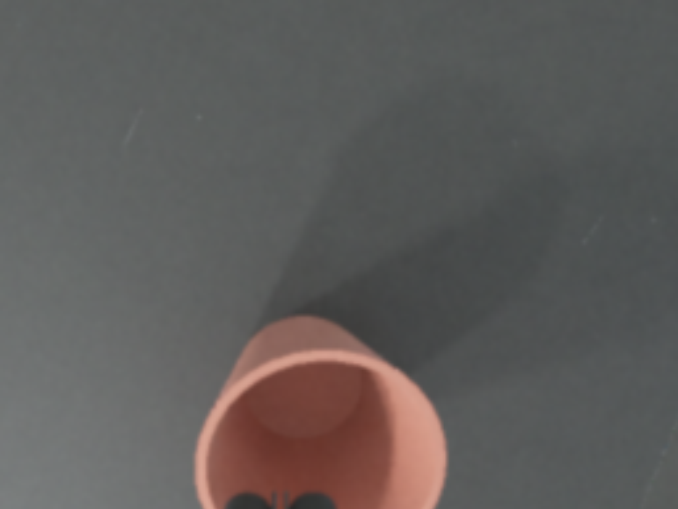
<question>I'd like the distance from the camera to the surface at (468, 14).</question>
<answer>28.7 centimetres</answer>
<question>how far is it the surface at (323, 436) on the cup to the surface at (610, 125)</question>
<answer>16.3 centimetres</answer>
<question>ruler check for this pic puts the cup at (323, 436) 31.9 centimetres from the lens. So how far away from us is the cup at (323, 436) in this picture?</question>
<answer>31.9 centimetres</answer>
